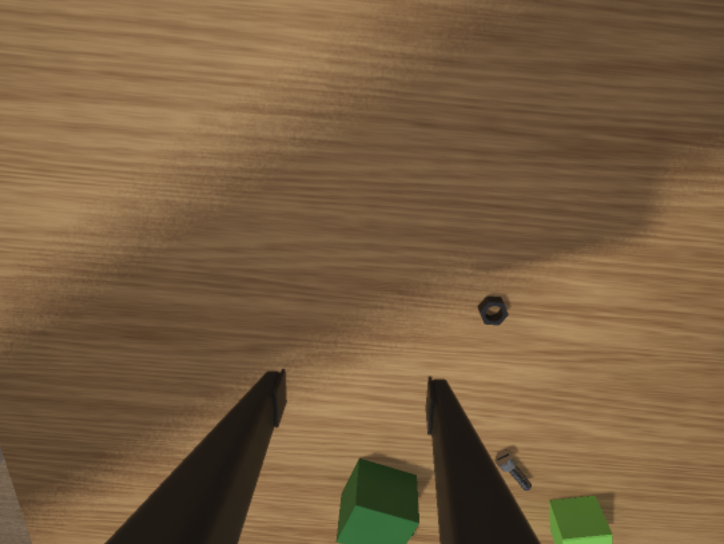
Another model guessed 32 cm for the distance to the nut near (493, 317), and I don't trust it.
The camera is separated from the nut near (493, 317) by 24.6 cm.
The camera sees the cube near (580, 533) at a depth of 27.8 cm.
